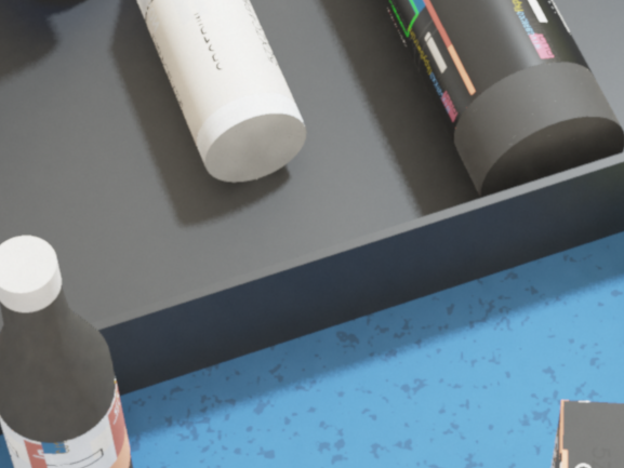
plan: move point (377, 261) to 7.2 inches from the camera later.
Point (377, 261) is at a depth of 46.6 inches.
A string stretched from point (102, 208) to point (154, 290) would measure 2.6 inches.
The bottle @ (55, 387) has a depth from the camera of 40.5 inches.
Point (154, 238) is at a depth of 49.5 inches.
